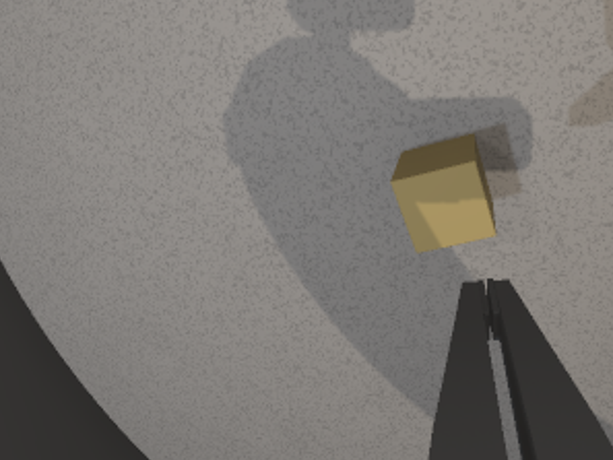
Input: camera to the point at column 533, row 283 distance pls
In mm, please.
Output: About 255mm
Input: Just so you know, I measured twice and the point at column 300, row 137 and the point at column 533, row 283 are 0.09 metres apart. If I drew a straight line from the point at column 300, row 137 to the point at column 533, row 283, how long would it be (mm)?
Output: 90mm
